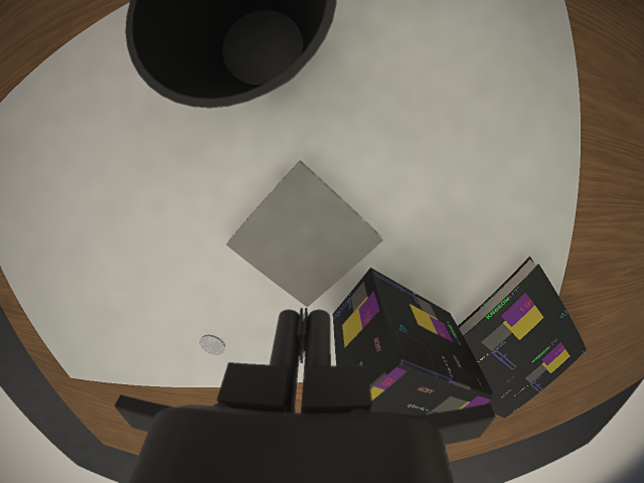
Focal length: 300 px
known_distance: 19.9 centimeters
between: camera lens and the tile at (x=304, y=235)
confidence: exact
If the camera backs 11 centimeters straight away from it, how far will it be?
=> 30.9 centimeters
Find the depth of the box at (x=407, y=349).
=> 14.7 centimeters
